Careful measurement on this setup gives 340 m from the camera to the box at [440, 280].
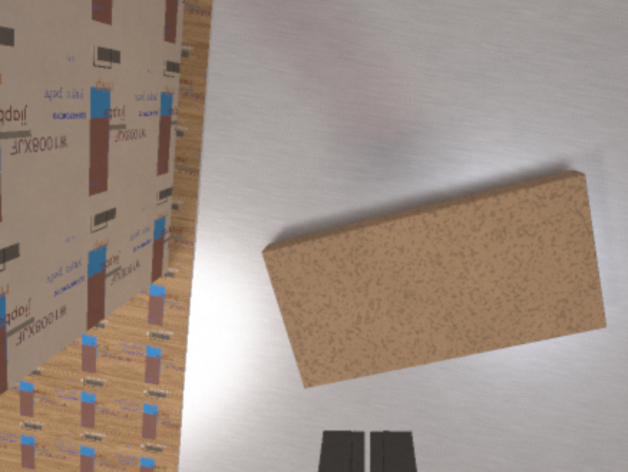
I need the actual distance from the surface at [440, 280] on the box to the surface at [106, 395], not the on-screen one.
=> 1312 millimetres
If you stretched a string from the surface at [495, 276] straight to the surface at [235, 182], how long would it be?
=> 183 millimetres
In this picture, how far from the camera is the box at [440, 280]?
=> 340 m can't be right. It looks like about 345 millimetres.
